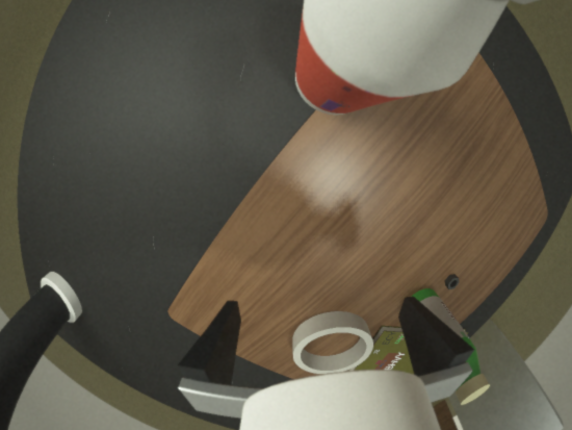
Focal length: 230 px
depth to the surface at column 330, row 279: 216 mm
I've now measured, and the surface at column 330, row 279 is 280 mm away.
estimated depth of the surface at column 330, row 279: 280 mm
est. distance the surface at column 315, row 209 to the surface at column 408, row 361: 356 mm
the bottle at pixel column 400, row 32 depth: 46 mm
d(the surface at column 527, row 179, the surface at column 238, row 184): 438 mm
